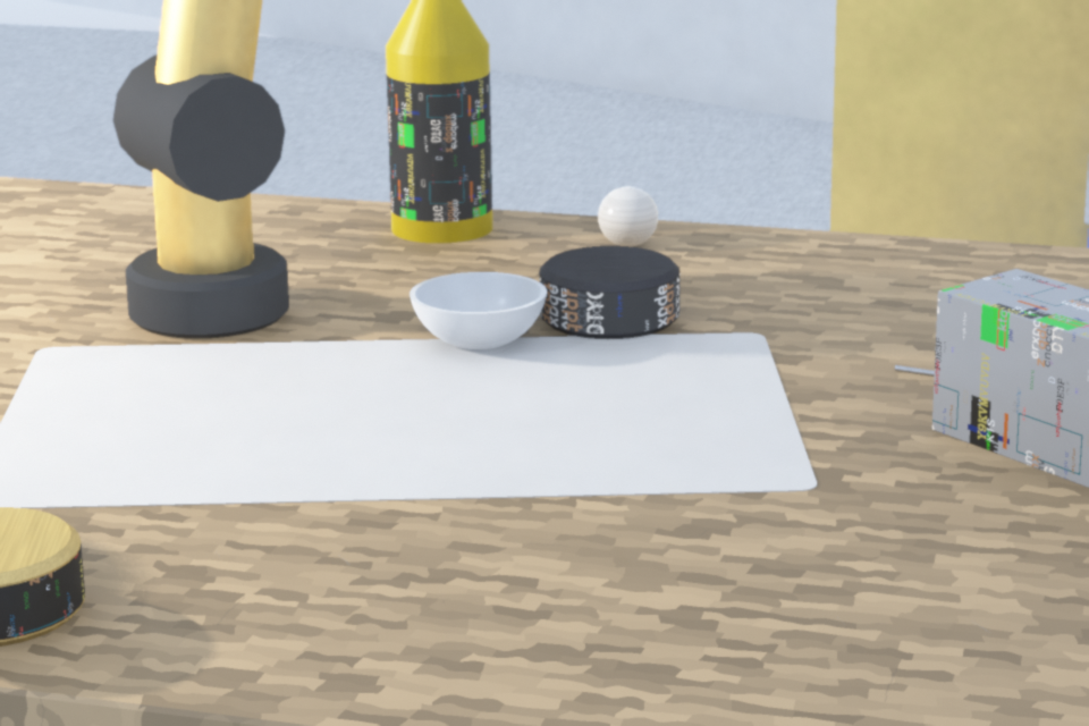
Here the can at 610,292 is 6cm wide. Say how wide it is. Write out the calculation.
Actual size = 6.0 cm (from the question)
Answer: 6.0 cm
